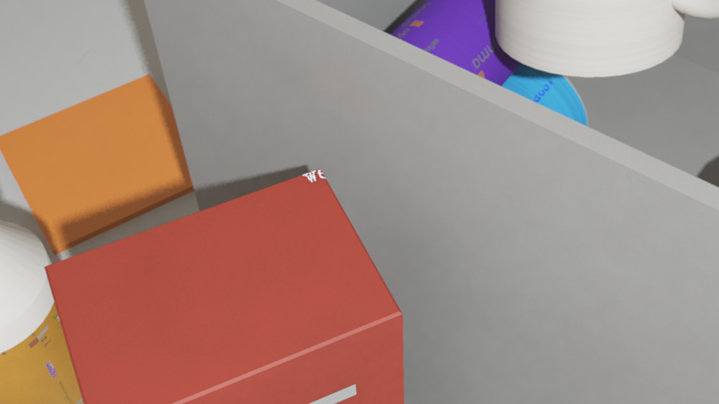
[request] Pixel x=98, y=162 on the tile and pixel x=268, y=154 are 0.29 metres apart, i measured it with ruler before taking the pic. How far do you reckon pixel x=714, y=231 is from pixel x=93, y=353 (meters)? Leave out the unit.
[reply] 0.228
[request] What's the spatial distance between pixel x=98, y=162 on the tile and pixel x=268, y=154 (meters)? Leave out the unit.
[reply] 0.29
